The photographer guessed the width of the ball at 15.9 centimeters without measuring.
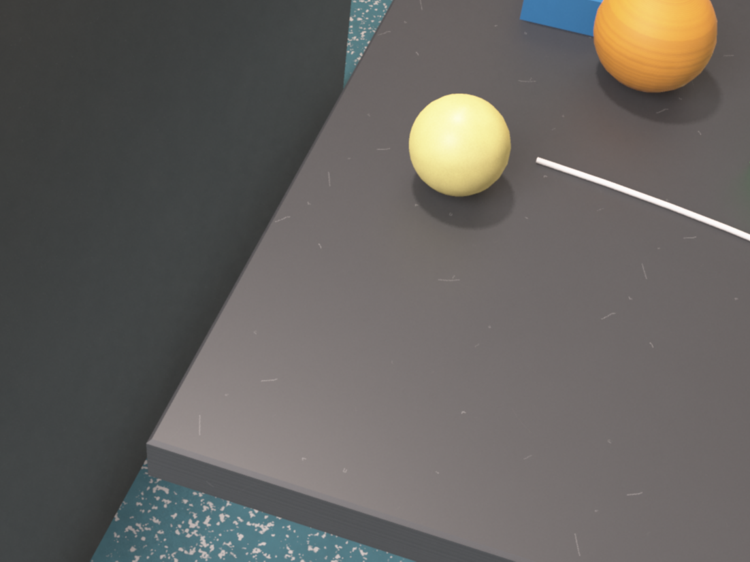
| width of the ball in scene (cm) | 5.5 |
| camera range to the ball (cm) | 69.8 |
